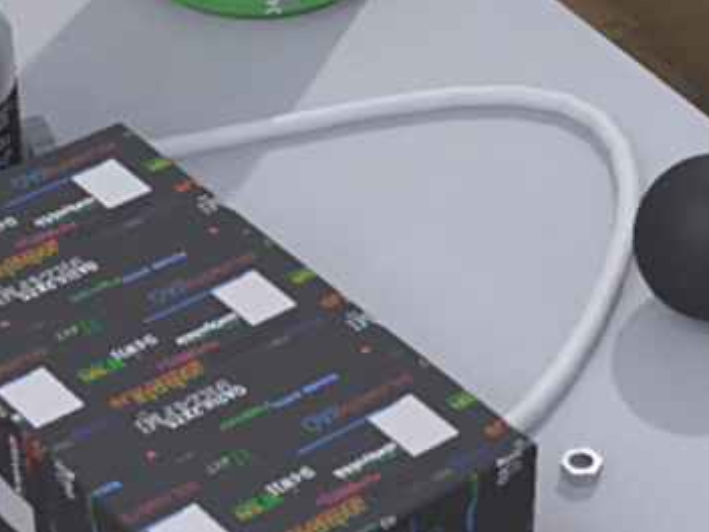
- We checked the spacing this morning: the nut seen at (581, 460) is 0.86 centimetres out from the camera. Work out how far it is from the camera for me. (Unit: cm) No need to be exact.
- It looks closer to 72 centimetres, so I'd double-check that 0.86 centimetres.
